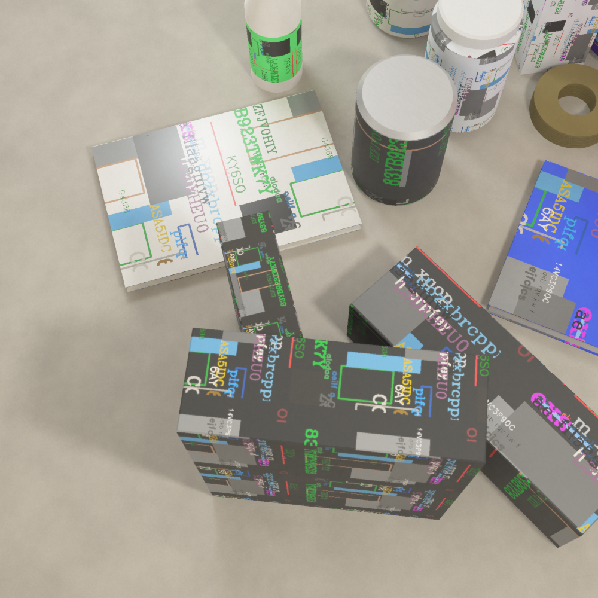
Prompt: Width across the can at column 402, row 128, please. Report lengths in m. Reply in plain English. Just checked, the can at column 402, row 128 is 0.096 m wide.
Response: 0.096 m wide.

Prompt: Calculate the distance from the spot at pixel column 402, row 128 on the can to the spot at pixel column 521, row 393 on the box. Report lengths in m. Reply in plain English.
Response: I get 0.276 m.

